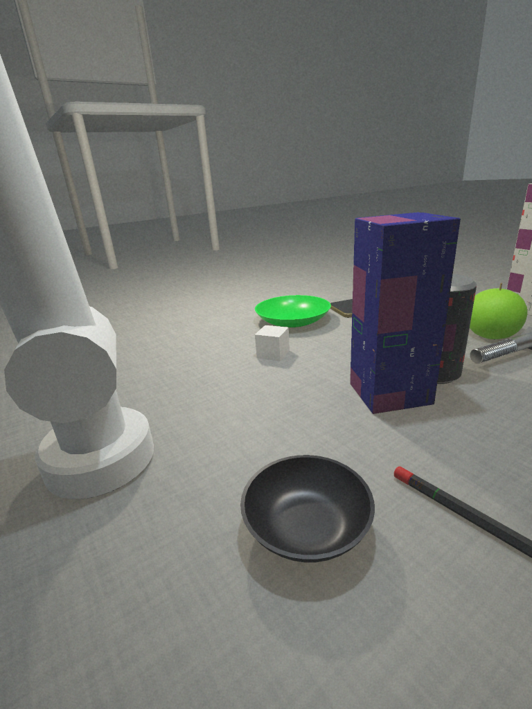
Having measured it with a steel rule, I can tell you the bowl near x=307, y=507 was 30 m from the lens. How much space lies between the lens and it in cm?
It looks closer to 30.4 cm, so I'd double-check that 30 m.
